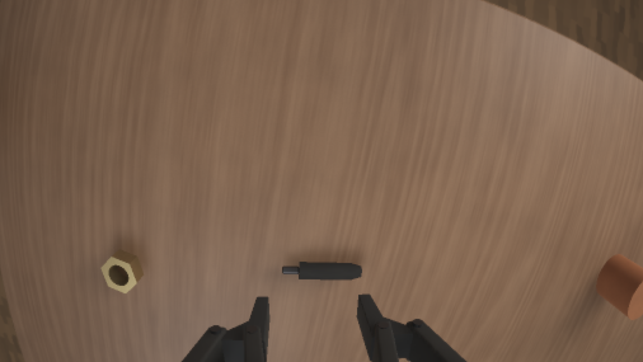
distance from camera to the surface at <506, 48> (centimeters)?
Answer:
20.6 cm
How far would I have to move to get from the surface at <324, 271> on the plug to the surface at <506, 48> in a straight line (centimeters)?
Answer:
19.2 cm
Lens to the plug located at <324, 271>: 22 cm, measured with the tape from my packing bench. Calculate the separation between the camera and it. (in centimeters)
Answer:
22 cm
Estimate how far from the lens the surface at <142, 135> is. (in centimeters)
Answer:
20.5 cm
